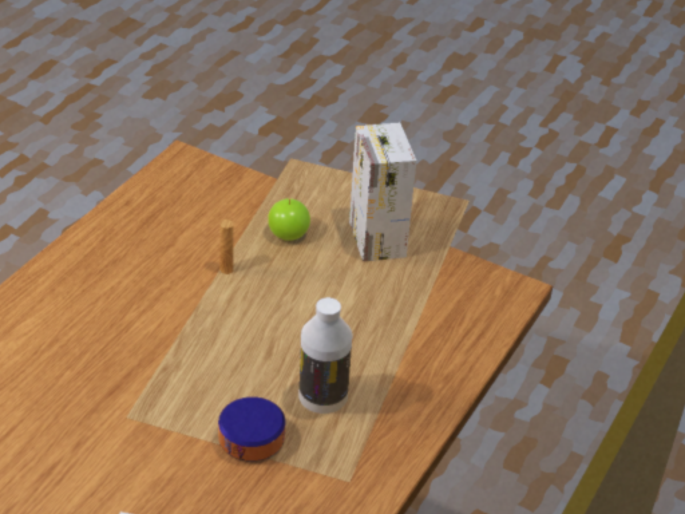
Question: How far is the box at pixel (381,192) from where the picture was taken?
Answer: 1.86 m.

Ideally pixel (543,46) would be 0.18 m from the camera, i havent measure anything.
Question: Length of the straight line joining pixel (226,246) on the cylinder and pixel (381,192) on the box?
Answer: 0.24 m.

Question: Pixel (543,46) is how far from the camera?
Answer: 3.73 m.

